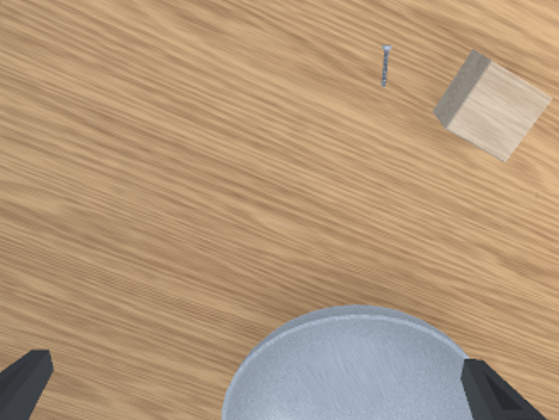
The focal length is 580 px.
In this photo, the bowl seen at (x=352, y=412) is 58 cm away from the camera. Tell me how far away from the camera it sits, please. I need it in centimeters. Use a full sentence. The bowl seen at (x=352, y=412) sits 58 cm from the camera.
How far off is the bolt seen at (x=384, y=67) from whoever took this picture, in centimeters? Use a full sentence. The range from the camera to the bolt seen at (x=384, y=67) is 45.1 cm.
